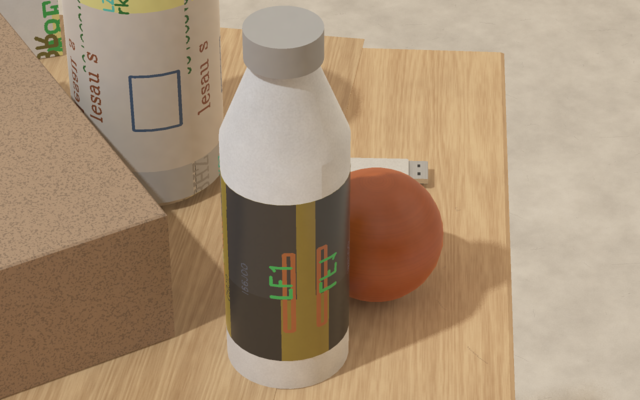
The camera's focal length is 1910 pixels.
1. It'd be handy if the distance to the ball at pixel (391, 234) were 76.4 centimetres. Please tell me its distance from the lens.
77.7 centimetres
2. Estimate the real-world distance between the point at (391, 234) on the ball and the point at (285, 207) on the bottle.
7.6 centimetres
